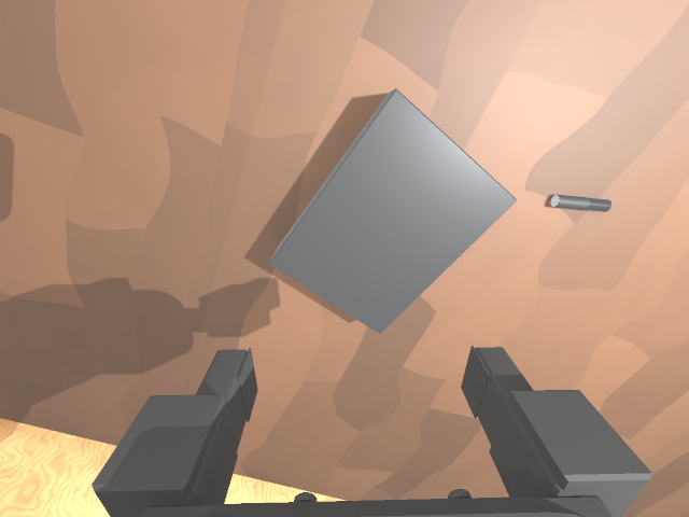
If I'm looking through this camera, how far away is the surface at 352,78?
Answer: ~0.216 m
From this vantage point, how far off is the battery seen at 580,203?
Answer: ~0.243 m
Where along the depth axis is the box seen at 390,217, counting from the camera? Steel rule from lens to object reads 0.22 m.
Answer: 0.22 m
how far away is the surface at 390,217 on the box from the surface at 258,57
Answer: ~0.146 m
